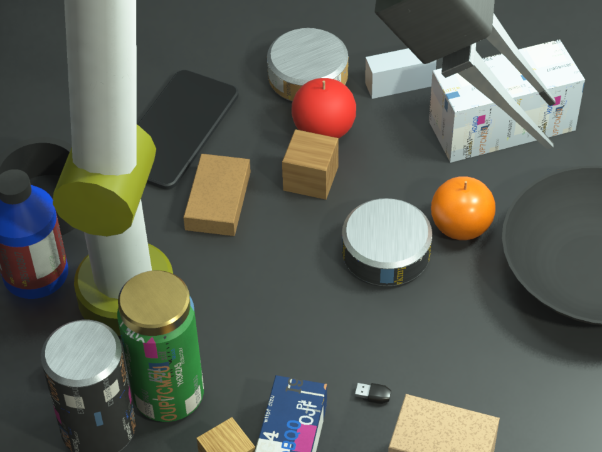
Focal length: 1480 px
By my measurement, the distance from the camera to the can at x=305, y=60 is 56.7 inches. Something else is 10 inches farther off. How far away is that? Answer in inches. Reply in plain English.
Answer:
Going by the figure you gave, it's 66.7 inches.
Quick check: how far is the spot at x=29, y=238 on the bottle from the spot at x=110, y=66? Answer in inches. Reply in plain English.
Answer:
It comes to 9.8 inches.
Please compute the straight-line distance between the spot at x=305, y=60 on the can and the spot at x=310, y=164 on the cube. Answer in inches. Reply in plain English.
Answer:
Straight line: 5.6 inches.
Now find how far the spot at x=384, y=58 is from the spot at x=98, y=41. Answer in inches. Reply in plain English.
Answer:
I get 18.5 inches.
